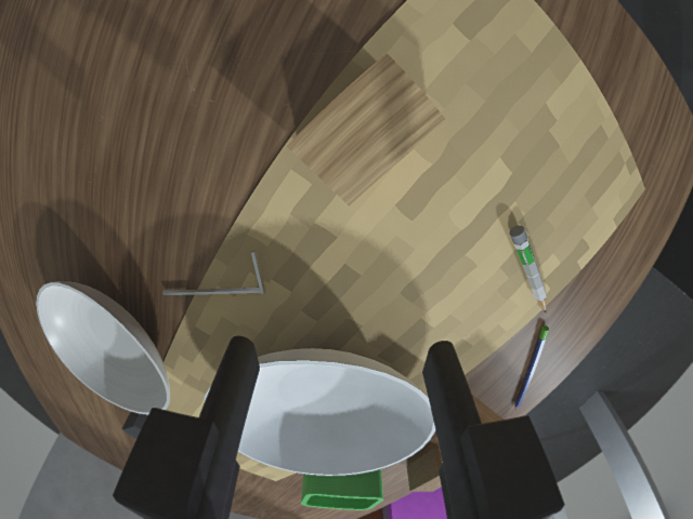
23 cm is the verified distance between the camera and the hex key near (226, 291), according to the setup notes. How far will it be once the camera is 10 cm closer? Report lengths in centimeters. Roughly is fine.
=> 13 cm
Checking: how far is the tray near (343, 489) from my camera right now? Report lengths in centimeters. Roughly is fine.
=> 35 cm
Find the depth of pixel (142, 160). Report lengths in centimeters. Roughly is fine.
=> 18 cm
